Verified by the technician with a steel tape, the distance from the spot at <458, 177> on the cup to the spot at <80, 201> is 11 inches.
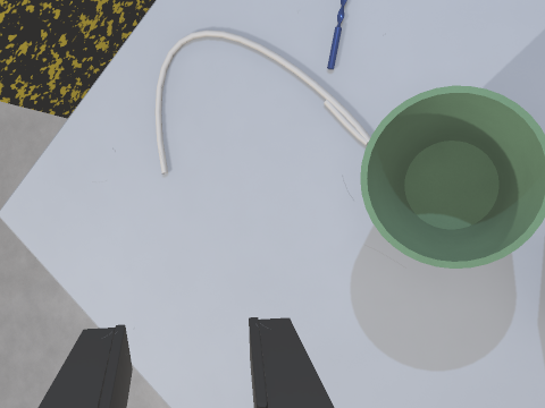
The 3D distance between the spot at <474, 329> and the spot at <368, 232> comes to 3 inches.
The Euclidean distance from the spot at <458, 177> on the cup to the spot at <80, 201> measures 11 inches.
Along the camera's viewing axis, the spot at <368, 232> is 16 inches out.
